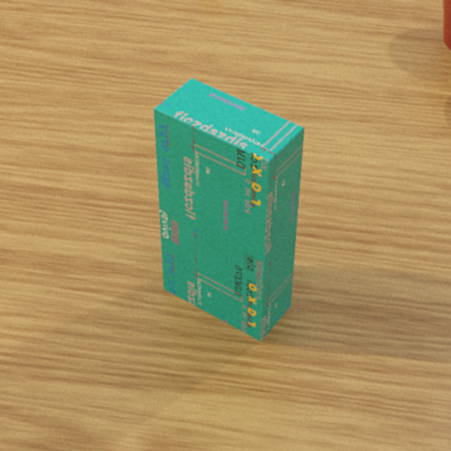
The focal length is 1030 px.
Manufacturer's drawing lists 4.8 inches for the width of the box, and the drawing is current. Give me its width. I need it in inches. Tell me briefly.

In reality, the box is 4.8 inches wide.

